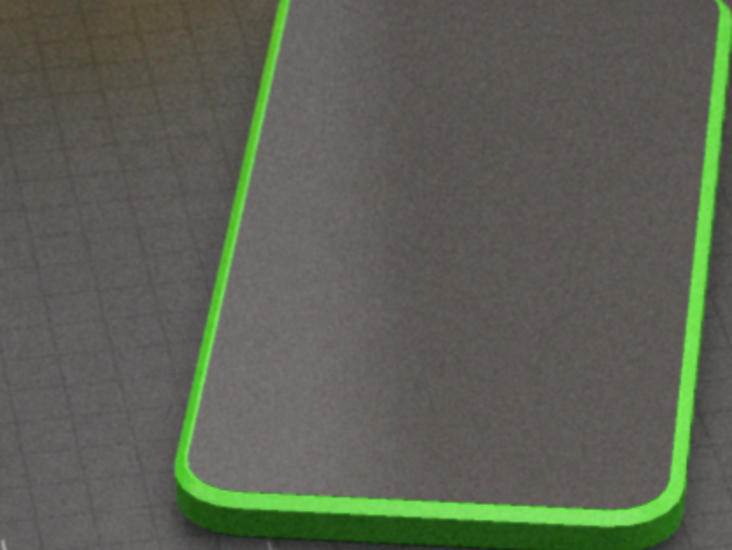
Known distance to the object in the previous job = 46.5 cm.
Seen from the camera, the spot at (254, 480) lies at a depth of 91.7 cm.
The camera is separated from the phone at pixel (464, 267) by 96.6 cm.
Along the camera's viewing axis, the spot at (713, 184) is 98.8 cm out.
